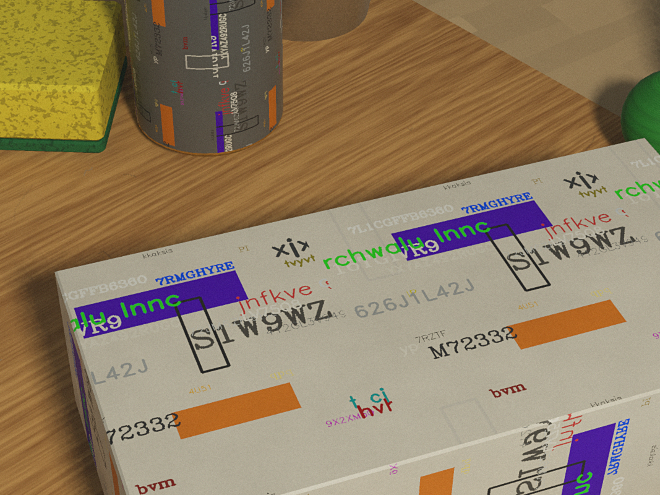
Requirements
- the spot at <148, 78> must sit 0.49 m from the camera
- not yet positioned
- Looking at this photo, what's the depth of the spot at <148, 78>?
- Depth: 0.59 m.
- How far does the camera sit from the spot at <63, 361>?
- Its depth is about 0.51 m.
